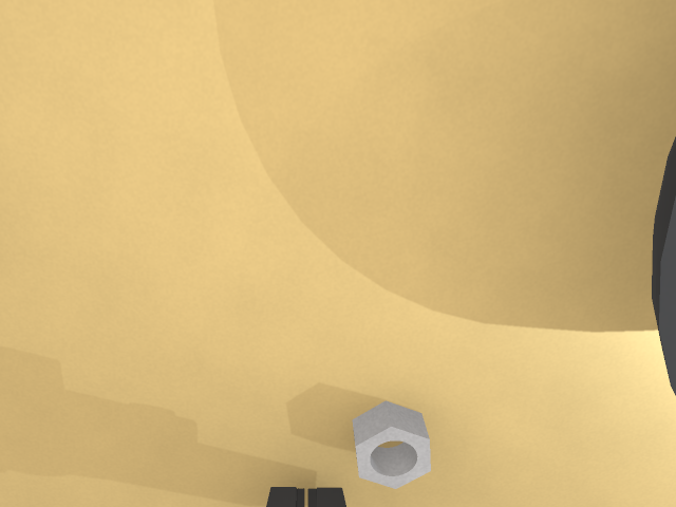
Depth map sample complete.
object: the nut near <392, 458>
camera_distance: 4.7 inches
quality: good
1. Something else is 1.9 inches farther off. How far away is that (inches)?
6.6 inches
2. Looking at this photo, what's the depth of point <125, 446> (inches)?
approx. 4.7 inches
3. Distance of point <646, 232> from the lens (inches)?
approx. 4.1 inches
